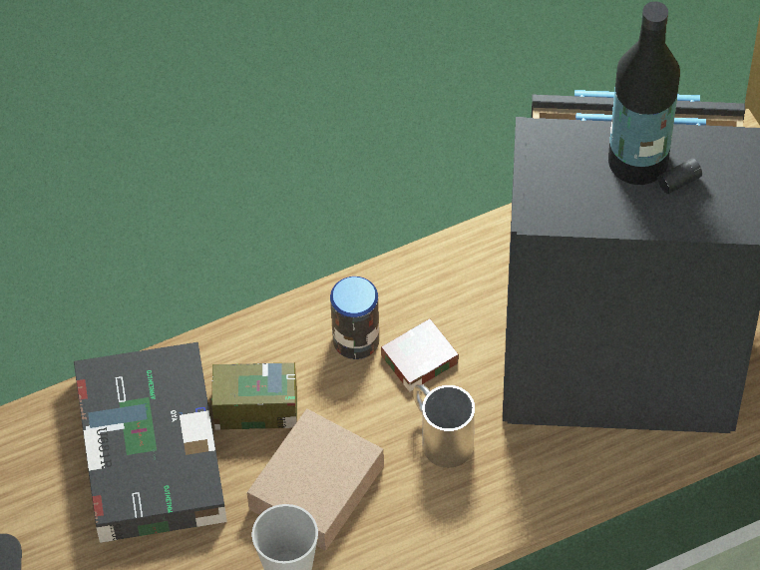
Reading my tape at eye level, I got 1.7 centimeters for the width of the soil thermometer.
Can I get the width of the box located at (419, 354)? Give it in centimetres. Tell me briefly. 9 centimeters or so.
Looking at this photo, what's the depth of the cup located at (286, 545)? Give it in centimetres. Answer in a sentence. The cup located at (286, 545) sits about 363 centimeters away.
